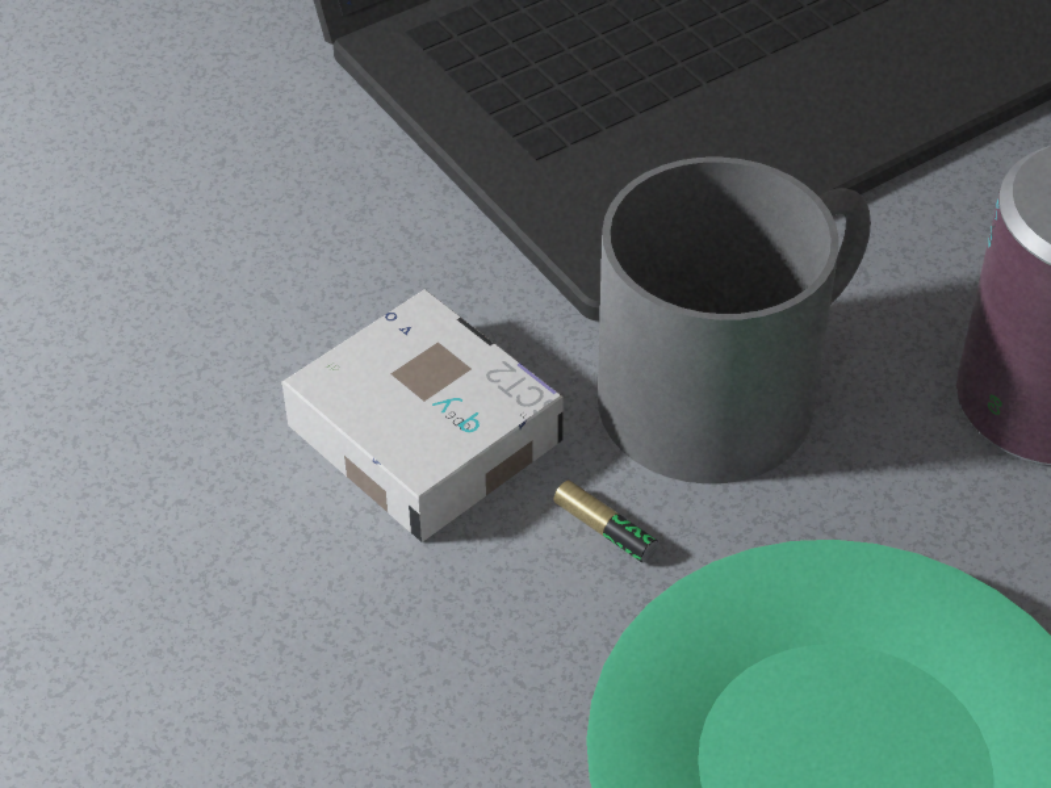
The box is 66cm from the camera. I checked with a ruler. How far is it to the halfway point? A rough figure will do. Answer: 33cm
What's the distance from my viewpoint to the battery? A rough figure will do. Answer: Roughly 65cm
